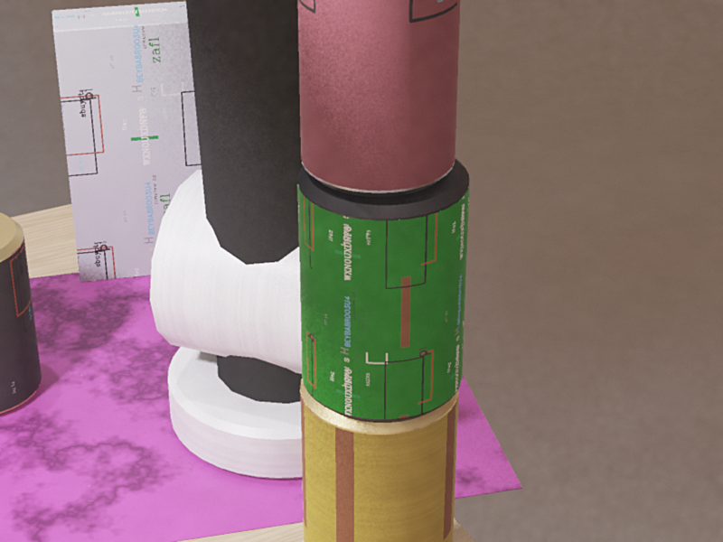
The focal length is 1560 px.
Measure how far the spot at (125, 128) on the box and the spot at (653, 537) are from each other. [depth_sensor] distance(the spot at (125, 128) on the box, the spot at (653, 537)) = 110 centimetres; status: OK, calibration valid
110 centimetres.

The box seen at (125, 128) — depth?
104.4 centimetres.

